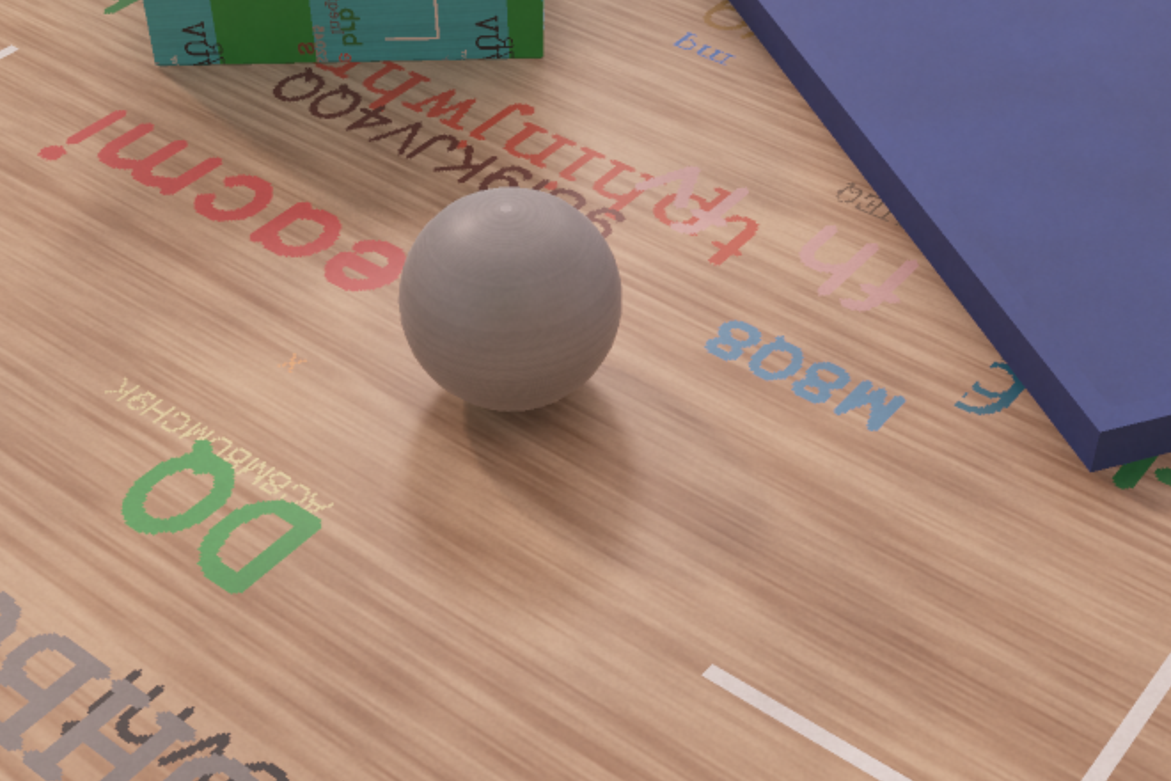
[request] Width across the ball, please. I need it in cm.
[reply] 4.1 centimetres
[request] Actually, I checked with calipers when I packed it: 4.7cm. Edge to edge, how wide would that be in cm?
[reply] 4.7 centimetres
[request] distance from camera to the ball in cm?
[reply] 37.2 centimetres
